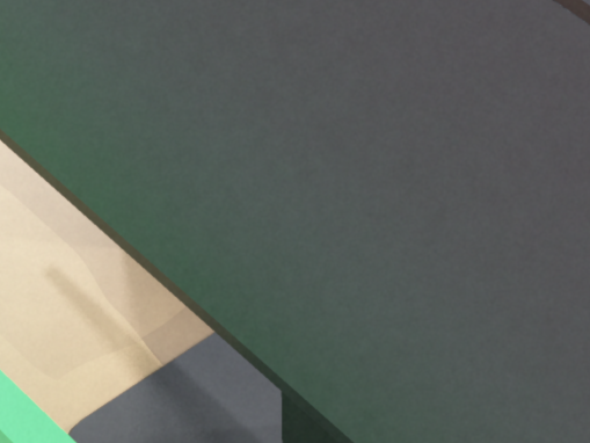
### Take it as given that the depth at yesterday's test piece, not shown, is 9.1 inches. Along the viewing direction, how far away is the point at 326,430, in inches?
42.3

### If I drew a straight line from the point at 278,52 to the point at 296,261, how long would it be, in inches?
4.7

